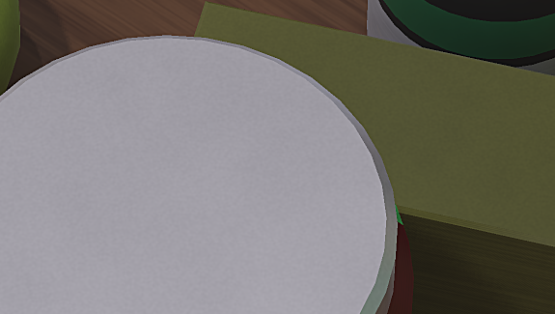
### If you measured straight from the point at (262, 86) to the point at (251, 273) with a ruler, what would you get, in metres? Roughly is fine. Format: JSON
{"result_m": 0.04}

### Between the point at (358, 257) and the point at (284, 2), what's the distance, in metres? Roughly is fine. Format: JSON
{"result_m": 0.19}

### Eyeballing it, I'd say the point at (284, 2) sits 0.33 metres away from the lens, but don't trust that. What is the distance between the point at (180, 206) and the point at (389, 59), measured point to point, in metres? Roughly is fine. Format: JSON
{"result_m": 0.12}

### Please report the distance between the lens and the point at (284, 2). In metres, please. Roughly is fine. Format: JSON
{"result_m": 0.82}

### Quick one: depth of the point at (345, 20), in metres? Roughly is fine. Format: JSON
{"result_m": 0.82}

